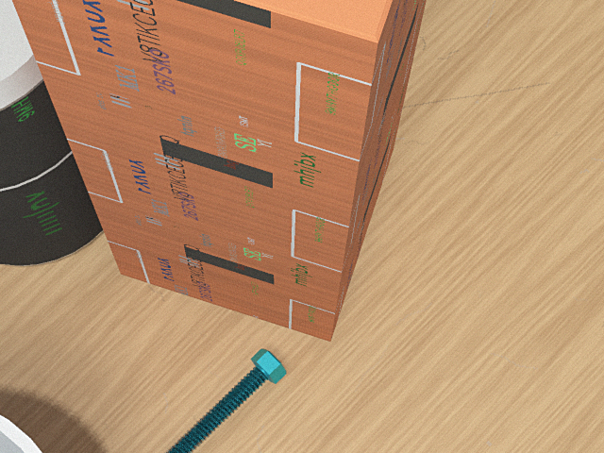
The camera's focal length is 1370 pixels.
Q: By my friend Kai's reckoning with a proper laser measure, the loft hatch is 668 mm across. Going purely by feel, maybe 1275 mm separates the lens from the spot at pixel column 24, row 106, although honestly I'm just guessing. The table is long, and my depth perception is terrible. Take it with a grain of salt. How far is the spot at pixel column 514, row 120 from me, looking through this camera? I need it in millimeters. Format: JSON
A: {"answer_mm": 439}
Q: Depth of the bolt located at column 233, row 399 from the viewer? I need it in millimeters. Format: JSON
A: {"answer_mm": 403}
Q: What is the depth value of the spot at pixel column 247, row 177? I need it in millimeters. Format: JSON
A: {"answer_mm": 298}
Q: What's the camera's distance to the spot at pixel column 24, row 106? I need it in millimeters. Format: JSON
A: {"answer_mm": 316}
